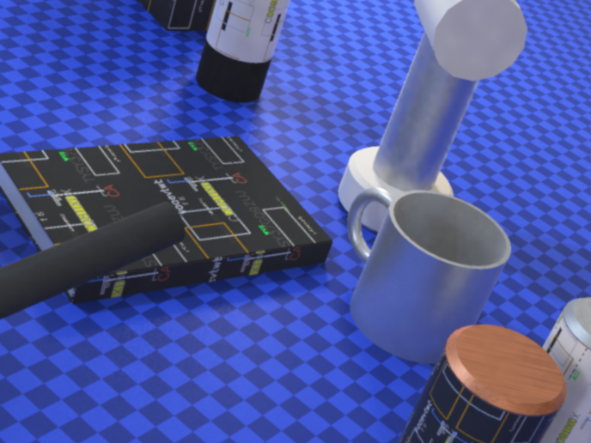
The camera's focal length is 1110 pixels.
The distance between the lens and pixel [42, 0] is 1019 millimetres.
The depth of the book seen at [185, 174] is 811 millimetres.
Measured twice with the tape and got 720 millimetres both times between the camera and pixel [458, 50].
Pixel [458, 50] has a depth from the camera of 720 millimetres.
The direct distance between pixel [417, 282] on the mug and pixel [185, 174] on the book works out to 186 millimetres.
